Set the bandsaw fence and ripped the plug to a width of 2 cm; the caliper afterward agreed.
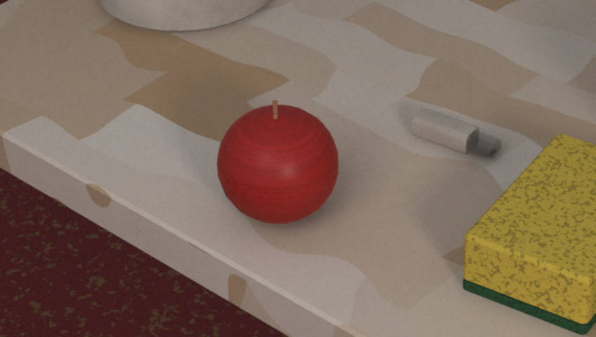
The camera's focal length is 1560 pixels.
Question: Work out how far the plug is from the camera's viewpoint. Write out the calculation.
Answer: Real size ≈ 2.0 cm (your figure)
Edge pixels: (451, 148), (461, 121)
Size in pixels = √((461 − 451)² + (148 − 121)²) = 29 px
Distance = focal length × real size / size in pixels = 1560 × 2.0 / 29 = 107.6 cm
